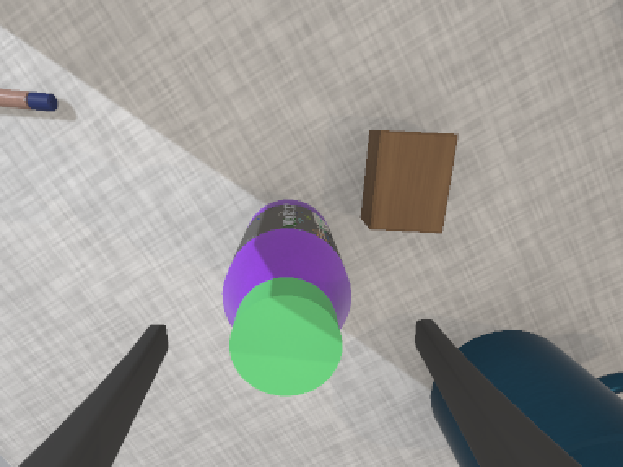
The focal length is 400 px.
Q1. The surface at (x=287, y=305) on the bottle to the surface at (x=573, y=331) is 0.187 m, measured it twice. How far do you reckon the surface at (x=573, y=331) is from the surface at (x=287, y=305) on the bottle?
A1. 0.187 m.

